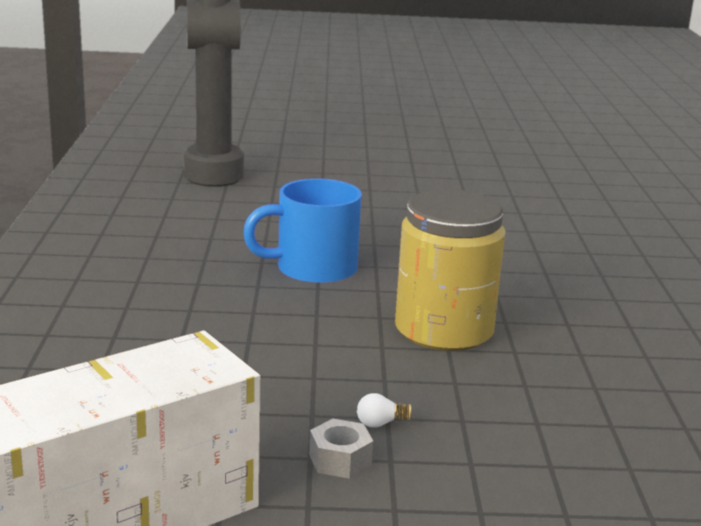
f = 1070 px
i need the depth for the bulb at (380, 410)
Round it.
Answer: Its depth is about 0.77 m.
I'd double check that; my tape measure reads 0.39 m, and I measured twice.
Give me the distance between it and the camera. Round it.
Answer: The stated value is 0.39 m.
